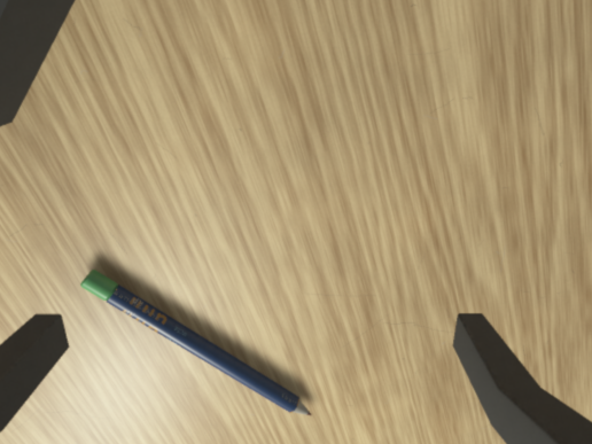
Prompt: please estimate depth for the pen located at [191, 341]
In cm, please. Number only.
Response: 22.5

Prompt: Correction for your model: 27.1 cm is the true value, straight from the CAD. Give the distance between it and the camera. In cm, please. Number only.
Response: 27.1

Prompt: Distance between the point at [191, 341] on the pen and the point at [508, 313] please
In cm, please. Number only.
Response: 20.1

